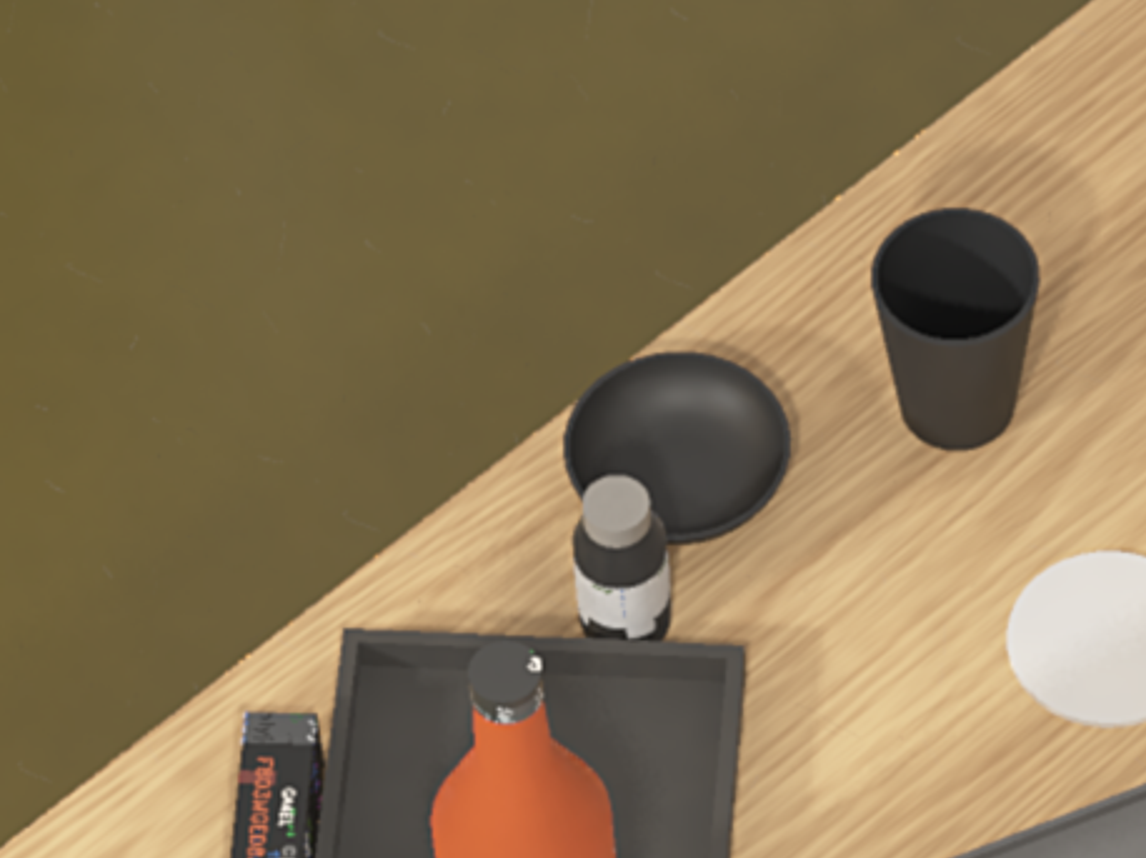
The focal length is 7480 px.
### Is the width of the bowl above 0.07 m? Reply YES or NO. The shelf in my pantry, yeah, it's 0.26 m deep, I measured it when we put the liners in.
YES.

